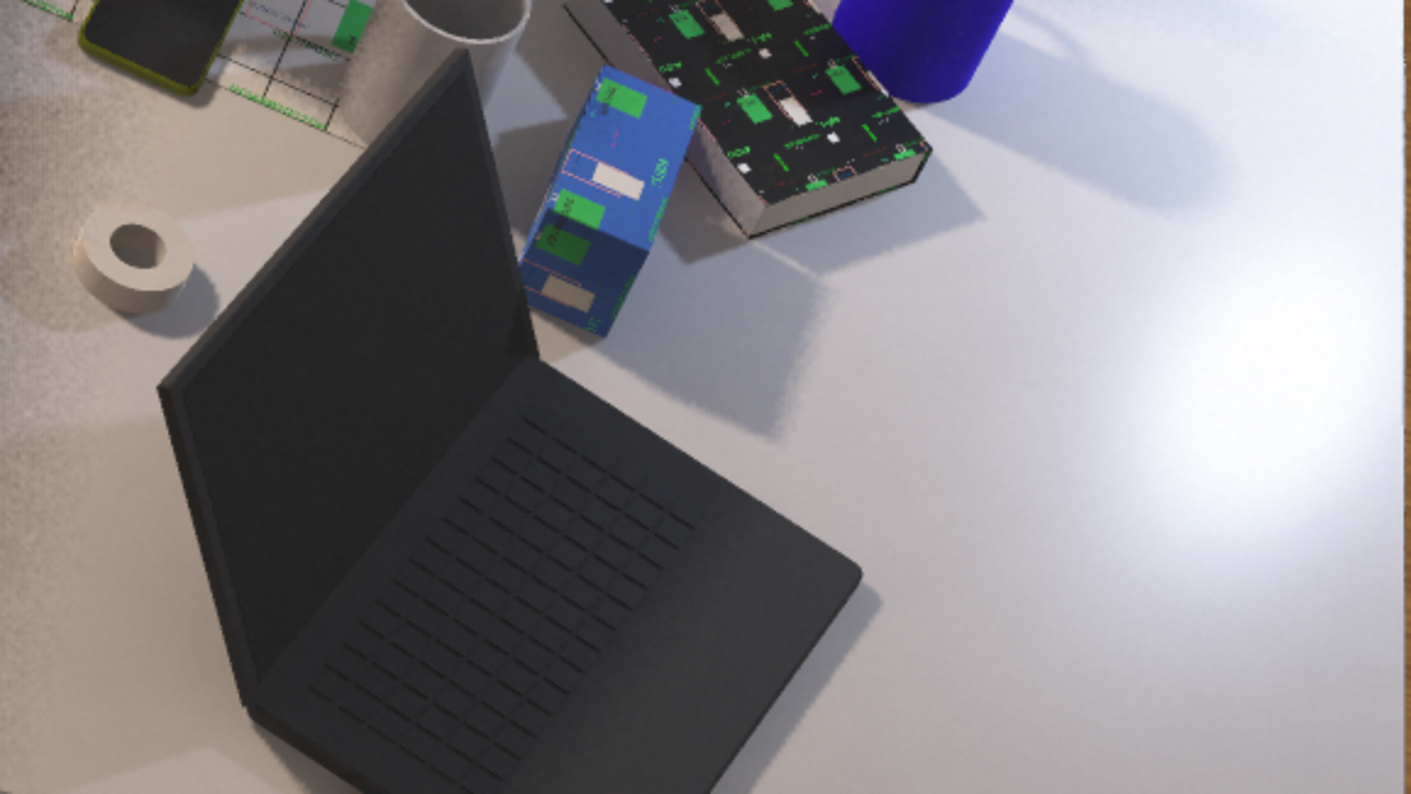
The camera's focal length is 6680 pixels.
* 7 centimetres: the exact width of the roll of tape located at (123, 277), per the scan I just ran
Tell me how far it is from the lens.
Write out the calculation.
True span = 7.0 cm (from the question)
Edges: (82, 235), (185, 280)
Apparent span = sqrt((185 - 82)^2 + (280 - 235)^2) = 112 px
Depth = focal length * true span / apparent span = 6680 * 7.0 / 112 = 417.5 cm
